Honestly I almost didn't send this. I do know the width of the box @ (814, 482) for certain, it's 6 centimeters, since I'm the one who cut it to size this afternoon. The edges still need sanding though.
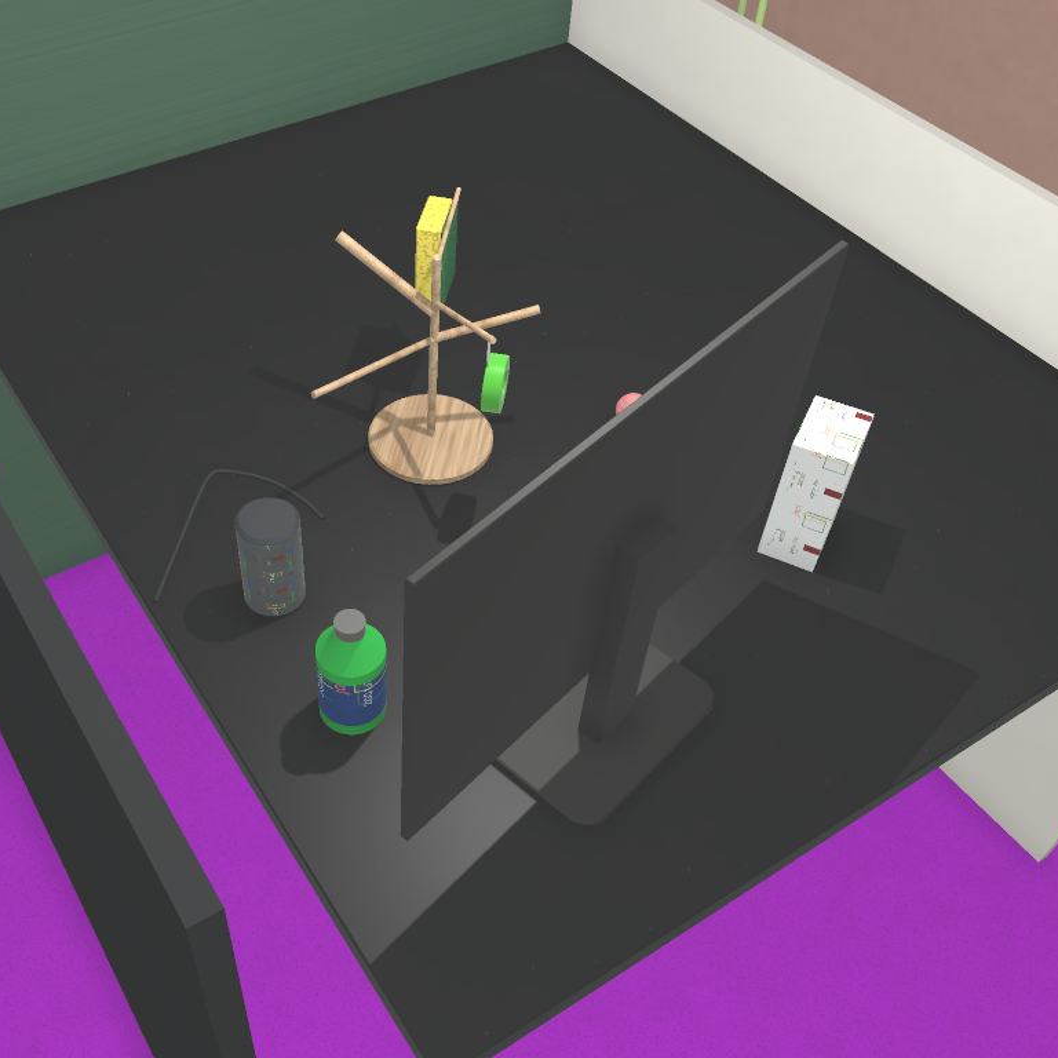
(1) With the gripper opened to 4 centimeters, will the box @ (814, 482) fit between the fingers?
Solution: No
